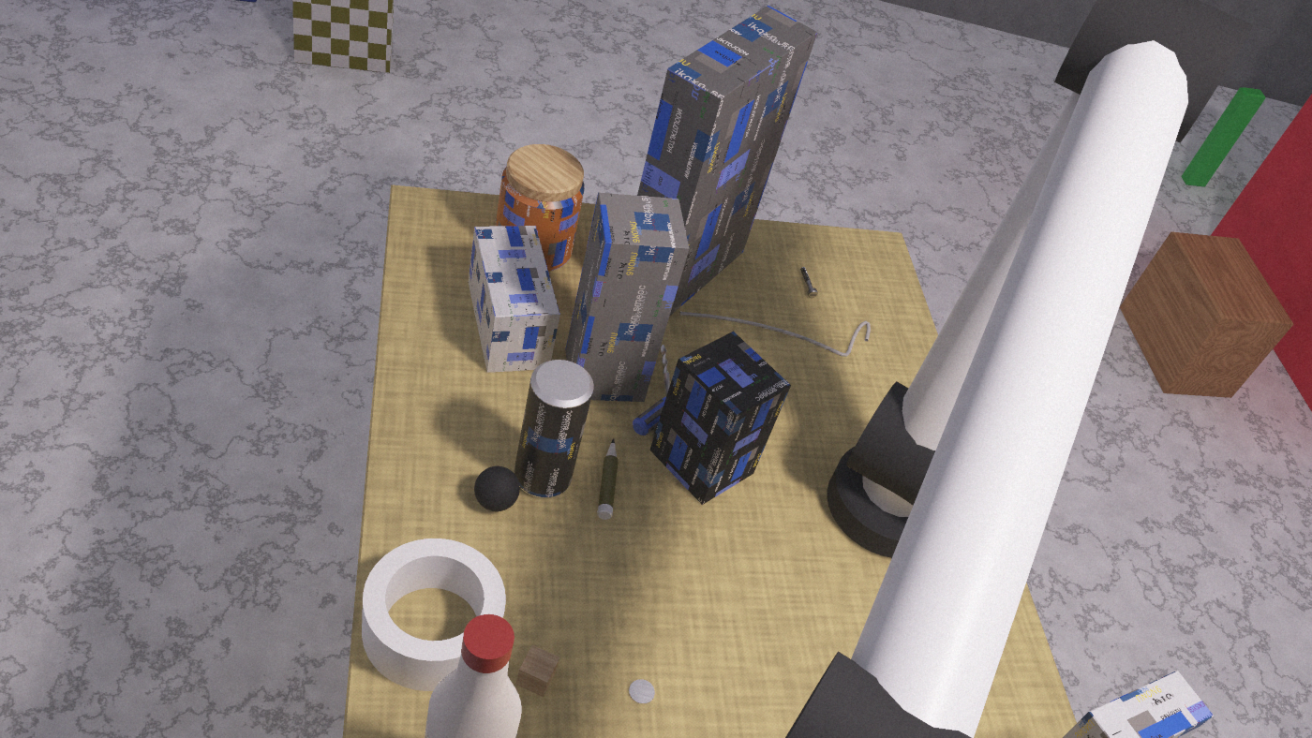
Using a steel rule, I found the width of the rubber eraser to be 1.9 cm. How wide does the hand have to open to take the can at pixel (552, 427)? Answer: 5.1 cm.
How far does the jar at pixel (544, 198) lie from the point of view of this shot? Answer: 117.2 cm.
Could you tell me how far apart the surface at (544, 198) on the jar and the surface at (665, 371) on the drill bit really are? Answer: 21.3 cm.
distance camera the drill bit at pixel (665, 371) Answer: 118.2 cm.
